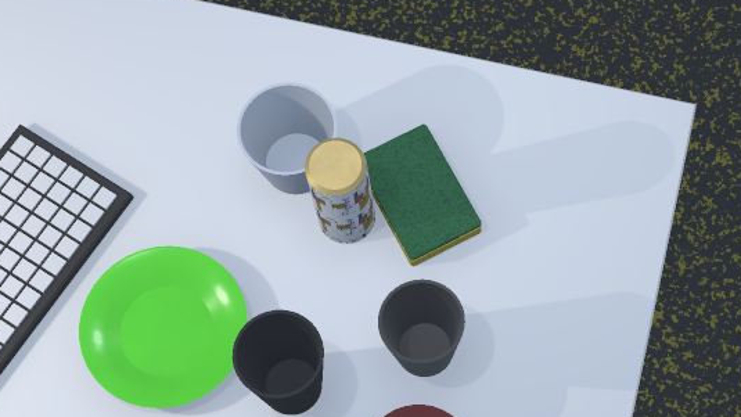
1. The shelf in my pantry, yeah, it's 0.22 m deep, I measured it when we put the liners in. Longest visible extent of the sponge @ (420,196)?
0.12 m end to end.
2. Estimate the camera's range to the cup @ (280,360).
The camera is 1.52 m from the cup @ (280,360).
